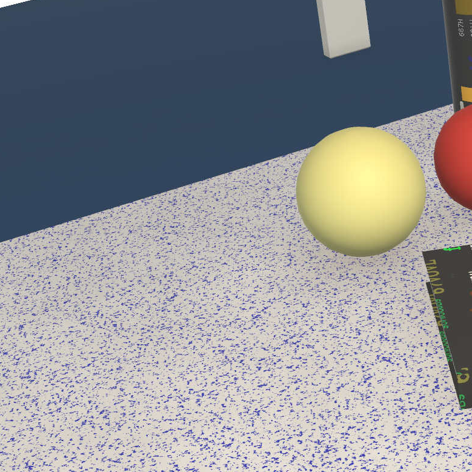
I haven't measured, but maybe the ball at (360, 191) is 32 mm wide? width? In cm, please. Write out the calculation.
Depth ≈ 74.2 cm
Edge pixels: (300, 167), (420, 215)
Size in the image = √((420 - 300)² + (215 - 167)²) = 129 px
Focal length ≈ 1470 px
Actual size = depth · size in the image / focal length = 74.2 · 129 / 1470 = 6.5 cm
